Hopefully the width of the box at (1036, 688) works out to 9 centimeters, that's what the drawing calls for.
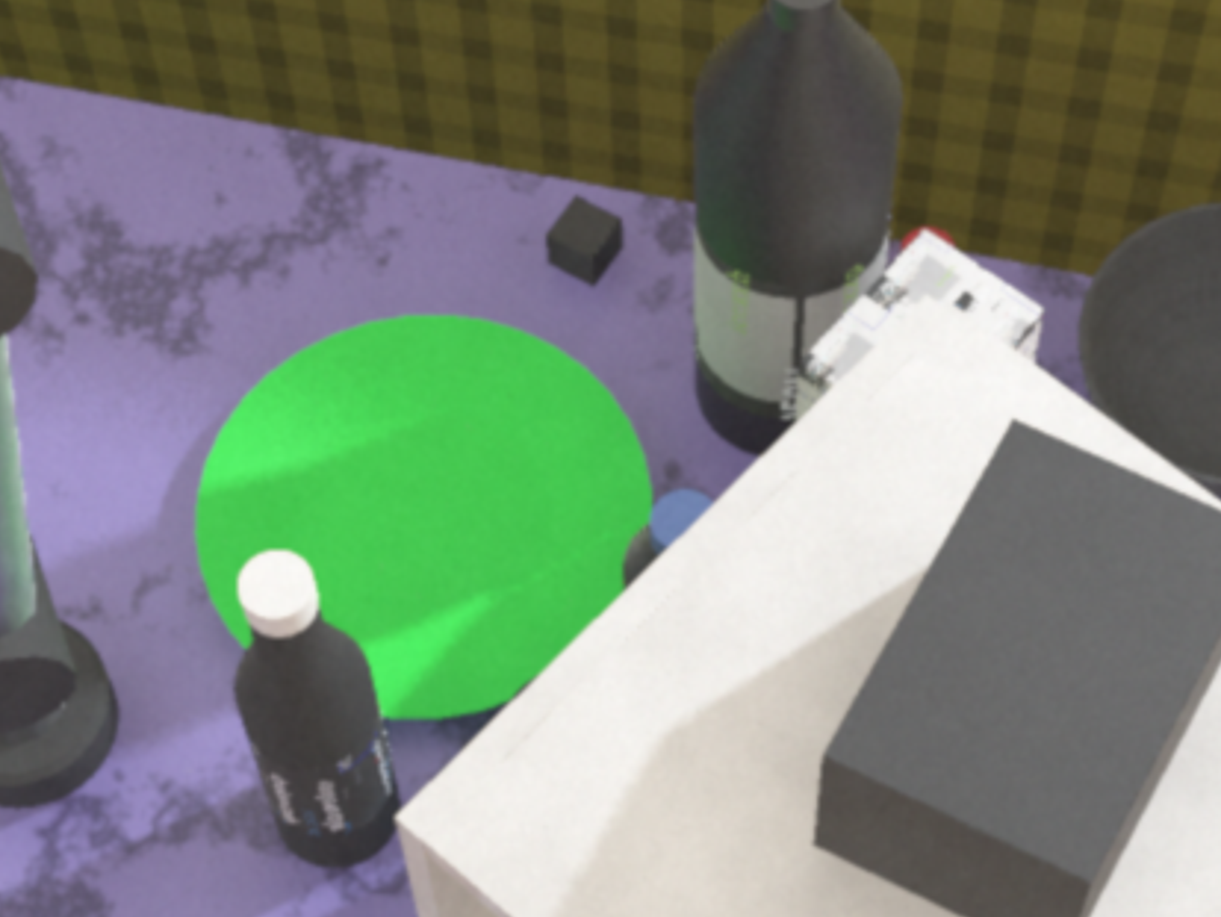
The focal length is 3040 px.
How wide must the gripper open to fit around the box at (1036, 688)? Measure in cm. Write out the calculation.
Depth: about 103.3 cm
Opposite edges: (904, 617), (1171, 755)
Span in pixels = sqrt((1171 - 904)^2 + (755 - 617)^2) = 301 px
Physical span = depth * span in pixels / focal length = 103.3 * 301 / 3040 = 10.2 cm
